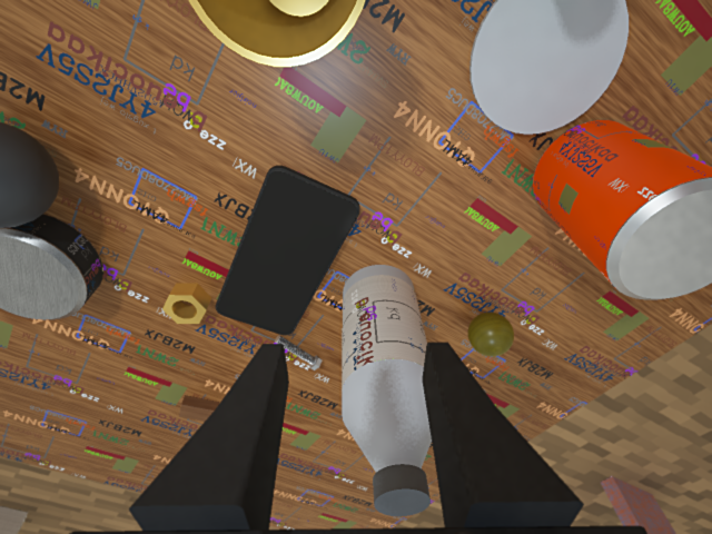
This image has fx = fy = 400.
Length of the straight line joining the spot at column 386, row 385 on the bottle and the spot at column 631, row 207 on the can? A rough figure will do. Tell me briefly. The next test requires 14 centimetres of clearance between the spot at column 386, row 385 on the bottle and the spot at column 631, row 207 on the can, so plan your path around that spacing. About 16 centimetres.
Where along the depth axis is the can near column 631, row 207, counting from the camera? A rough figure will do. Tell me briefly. Estimated at 20 centimetres.
